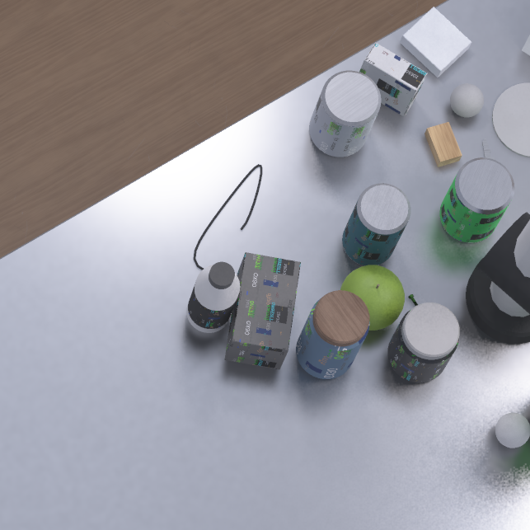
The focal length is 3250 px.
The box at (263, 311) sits 12.8 feet from the camera.
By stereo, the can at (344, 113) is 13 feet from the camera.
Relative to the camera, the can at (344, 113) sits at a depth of 13 feet.
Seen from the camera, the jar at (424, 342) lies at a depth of 12.7 feet.
